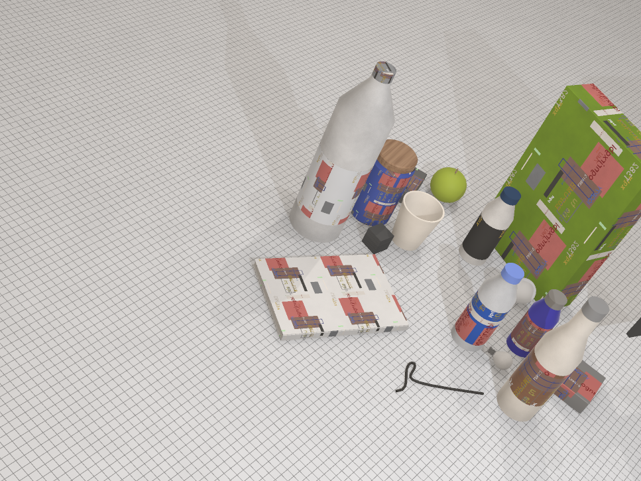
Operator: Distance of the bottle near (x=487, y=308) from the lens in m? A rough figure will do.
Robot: 1.3 m
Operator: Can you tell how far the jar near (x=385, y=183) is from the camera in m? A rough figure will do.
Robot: 1.4 m
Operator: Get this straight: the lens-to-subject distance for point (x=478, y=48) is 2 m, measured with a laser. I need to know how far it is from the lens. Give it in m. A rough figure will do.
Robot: 2 m
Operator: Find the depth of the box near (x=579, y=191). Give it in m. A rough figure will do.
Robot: 1.4 m
